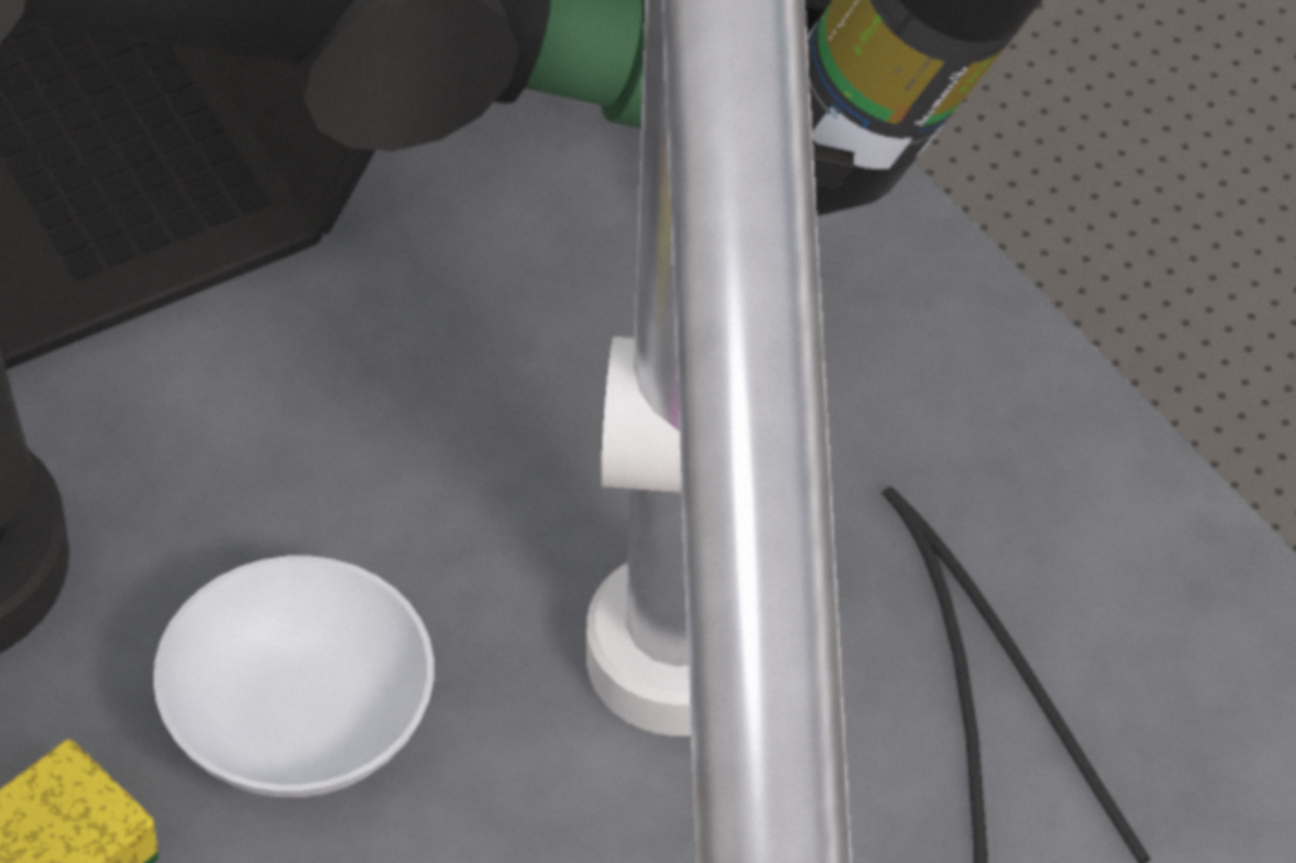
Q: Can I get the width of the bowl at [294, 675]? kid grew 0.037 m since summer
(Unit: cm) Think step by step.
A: Distance ≈ 181.6 cm
Edges: (154, 677), (431, 677)
Size in pixels = 431 - 154 = 277 px
Focal length ≈ 3880 px
True size = distance × size in pixels / focal length = 181.6 × 277 / 3880 = 13.0 cm
